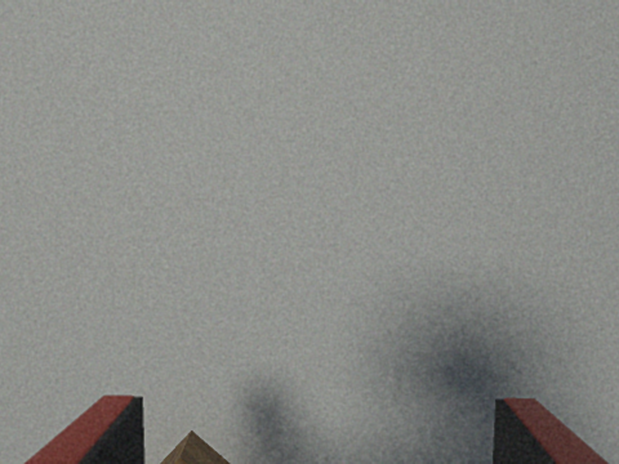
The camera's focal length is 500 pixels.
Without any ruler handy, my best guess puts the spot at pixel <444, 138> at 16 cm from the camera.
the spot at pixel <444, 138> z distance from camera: 18.8 cm.
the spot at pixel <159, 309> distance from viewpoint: 19 cm.
